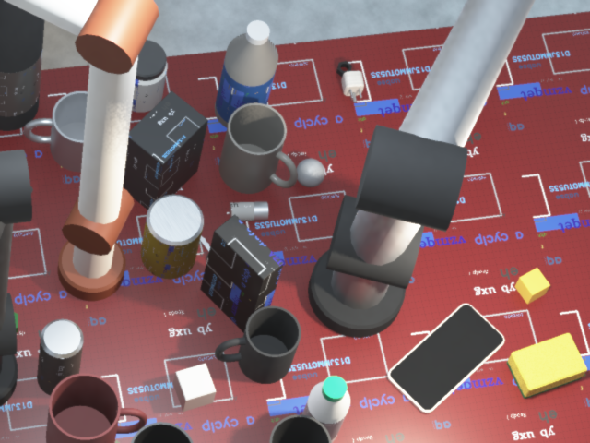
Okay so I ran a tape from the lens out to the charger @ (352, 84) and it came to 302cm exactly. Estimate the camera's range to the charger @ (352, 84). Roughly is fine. 302cm
